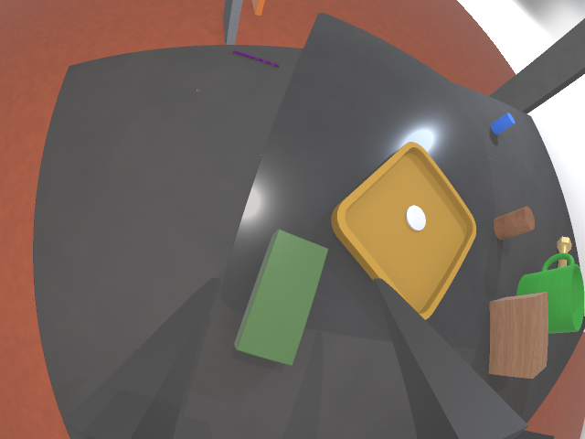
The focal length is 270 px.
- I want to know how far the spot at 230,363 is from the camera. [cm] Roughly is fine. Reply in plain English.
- 17 centimetres.
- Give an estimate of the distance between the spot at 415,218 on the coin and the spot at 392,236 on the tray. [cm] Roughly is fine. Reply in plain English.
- Just about 3 centimetres.
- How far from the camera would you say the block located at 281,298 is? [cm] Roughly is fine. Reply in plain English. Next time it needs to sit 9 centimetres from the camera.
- Close to 17 centimetres.
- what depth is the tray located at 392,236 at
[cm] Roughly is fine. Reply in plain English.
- Looks like 23 centimetres.
